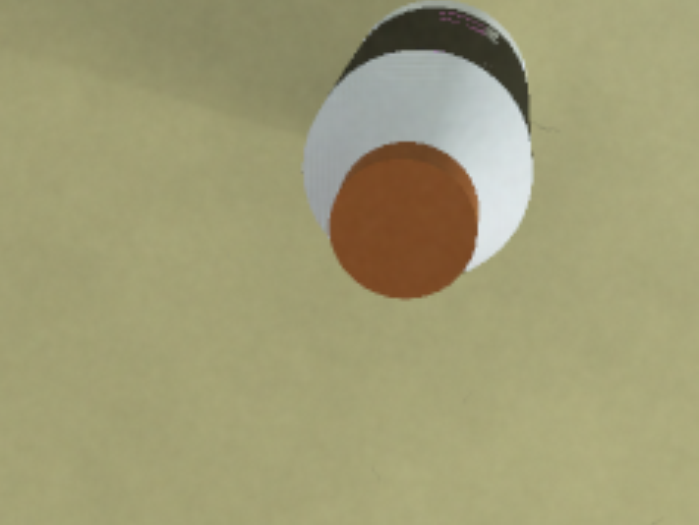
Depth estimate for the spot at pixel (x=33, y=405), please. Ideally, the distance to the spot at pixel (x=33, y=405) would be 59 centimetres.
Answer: roughly 42.3 centimetres
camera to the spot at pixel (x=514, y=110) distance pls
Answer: roughly 28 centimetres
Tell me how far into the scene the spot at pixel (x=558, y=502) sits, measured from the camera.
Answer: roughly 41.3 centimetres
